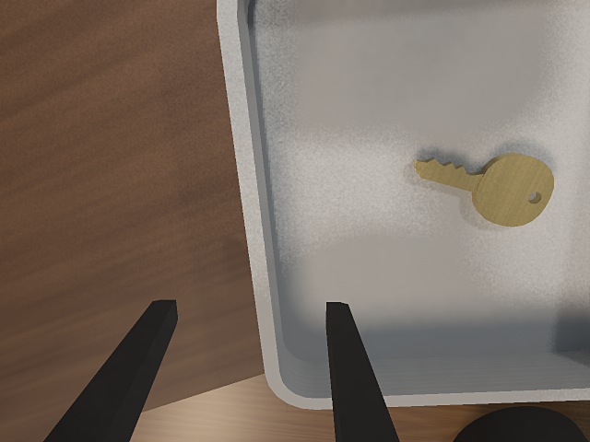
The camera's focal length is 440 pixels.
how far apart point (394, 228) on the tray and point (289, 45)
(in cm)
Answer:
6.6 cm
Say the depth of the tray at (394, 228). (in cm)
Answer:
14.4 cm
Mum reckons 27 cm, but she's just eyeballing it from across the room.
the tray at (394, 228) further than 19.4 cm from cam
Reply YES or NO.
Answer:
NO
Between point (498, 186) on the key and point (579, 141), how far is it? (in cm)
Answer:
2.7 cm
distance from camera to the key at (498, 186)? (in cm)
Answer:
13.3 cm
